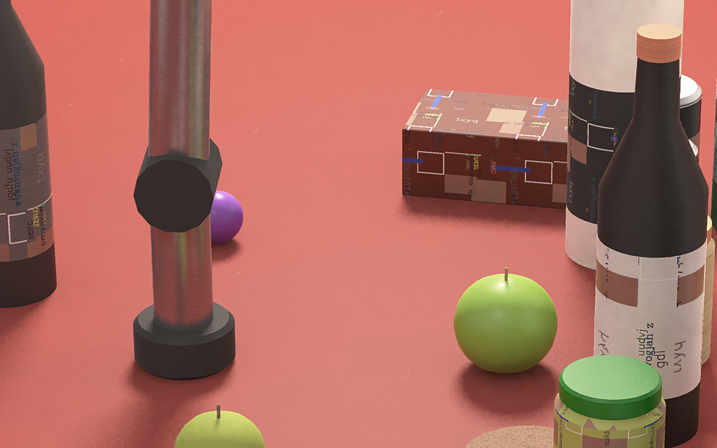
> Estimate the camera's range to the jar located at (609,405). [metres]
1.8
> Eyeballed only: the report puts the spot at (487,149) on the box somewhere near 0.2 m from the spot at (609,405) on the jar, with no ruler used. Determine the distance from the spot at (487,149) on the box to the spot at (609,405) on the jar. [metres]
0.6
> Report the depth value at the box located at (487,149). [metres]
2.4
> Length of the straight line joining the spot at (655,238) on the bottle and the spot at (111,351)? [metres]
0.5
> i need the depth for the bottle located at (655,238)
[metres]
2
